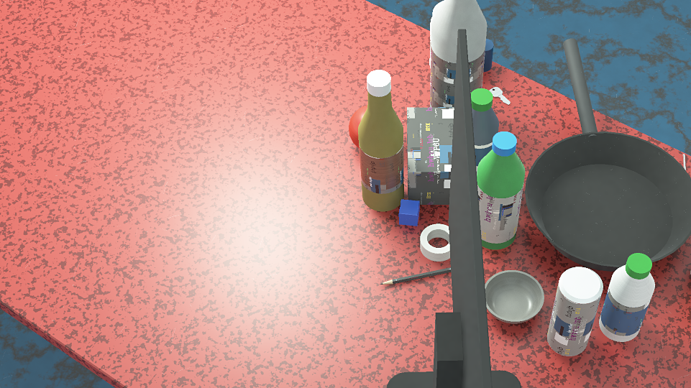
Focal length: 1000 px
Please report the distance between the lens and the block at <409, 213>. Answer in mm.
approx. 1386 mm

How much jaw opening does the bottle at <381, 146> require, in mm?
approx. 58 mm

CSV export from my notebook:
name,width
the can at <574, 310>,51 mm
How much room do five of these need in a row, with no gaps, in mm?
255 mm

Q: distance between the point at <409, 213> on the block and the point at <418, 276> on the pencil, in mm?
approx. 96 mm

